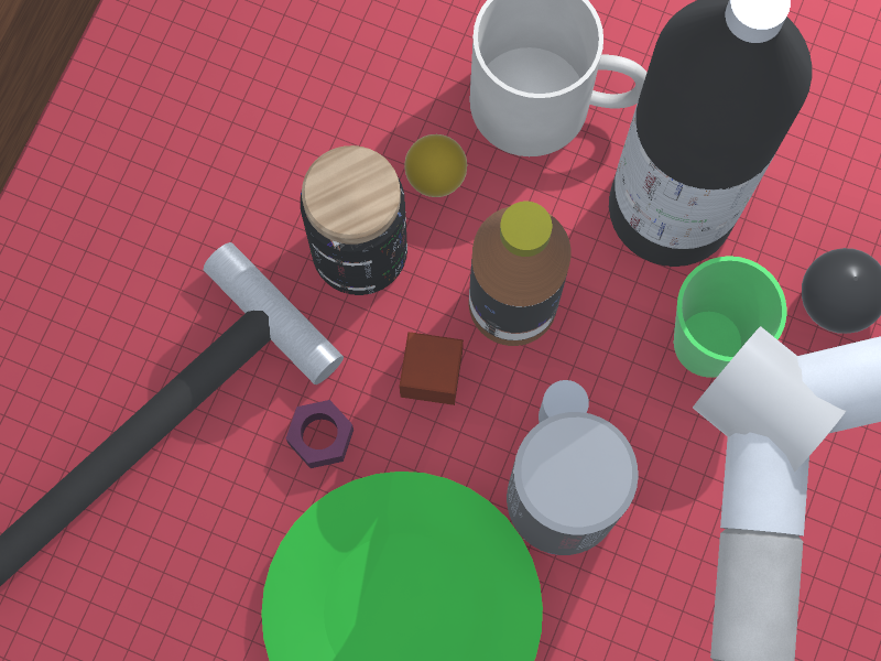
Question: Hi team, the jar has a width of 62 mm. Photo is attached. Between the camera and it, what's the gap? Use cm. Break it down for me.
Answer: True size ≈ 6.2 cm (given)
Endpoints: (307, 232), (404, 208)
Size in the image = √((404 − 307)² + (232 − 208)²) = 100 px
Focal length ≈ 1600 px
Distance from the camera = focal length × true size / size in the image = 1600 × 6.2 / 100 = 99.2 cm
